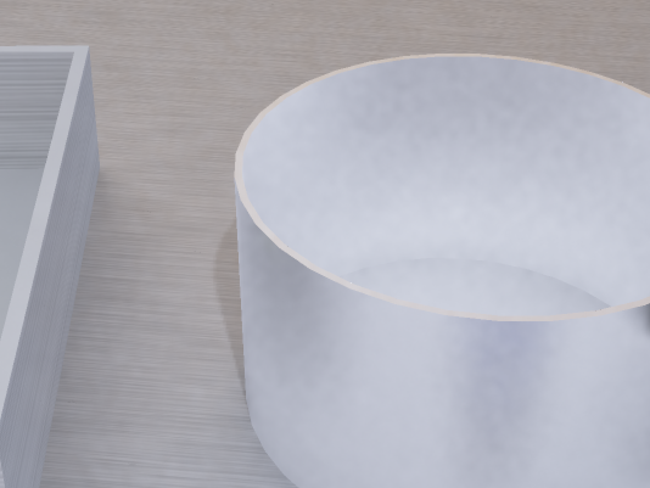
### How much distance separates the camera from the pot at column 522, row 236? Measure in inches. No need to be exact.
25

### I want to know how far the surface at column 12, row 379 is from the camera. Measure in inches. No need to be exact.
18

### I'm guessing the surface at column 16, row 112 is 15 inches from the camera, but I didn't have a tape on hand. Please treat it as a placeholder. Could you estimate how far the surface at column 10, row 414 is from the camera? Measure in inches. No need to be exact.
18

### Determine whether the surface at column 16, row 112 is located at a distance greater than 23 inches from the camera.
yes

